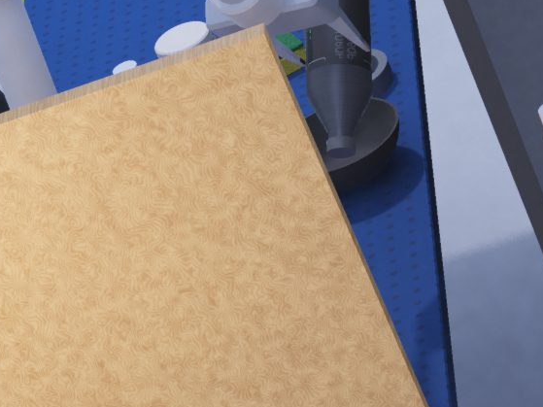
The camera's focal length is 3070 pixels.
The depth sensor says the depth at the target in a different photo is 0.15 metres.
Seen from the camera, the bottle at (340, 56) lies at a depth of 3.18 metres.
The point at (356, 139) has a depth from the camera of 3.51 metres.
